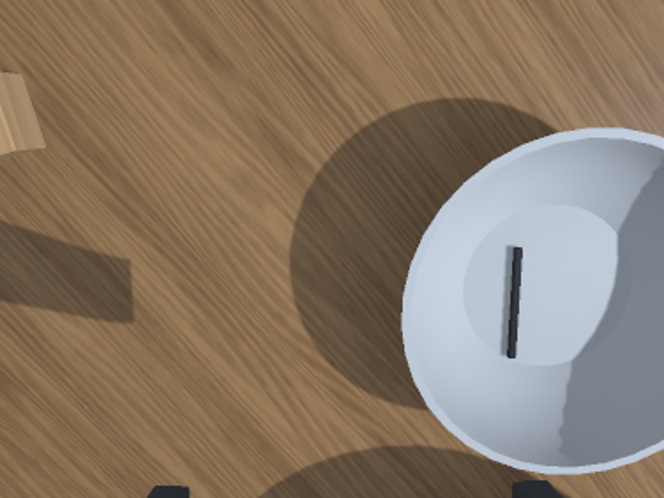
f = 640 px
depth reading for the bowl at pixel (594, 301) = 24.6 cm
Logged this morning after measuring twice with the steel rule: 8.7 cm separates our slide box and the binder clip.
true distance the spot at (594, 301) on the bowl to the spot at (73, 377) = 20.7 cm
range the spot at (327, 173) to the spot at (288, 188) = 1.5 cm
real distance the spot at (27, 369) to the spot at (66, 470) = 4.7 cm
